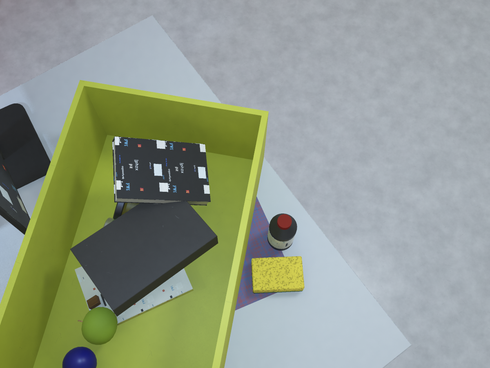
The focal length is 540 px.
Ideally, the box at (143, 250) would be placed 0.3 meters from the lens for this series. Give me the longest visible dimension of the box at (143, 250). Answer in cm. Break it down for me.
Distance ≈ 103.2 cm
Edge pixels: (93, 282), (195, 211)
Size in pixels = √((195 - 93)² + (282 - 211)²) = 124 px
True size = distance × size in pixels / focal length = 103.2 × 124 / 540 = 23.7 cm
